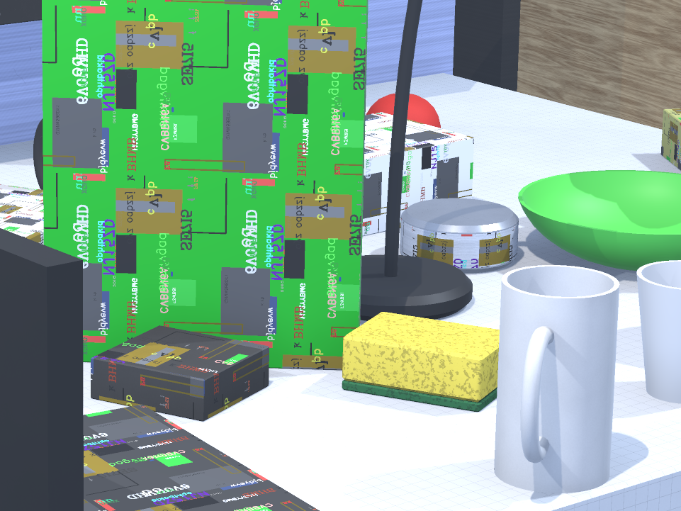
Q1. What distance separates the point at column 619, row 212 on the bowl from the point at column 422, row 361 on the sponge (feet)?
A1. About 1.4ft

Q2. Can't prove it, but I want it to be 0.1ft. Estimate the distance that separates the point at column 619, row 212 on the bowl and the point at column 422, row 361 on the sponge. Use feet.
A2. About 1.4ft

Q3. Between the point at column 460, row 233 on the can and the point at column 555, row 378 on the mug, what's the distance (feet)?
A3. About 1.4ft

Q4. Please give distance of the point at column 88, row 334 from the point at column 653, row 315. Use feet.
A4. About 1.2ft

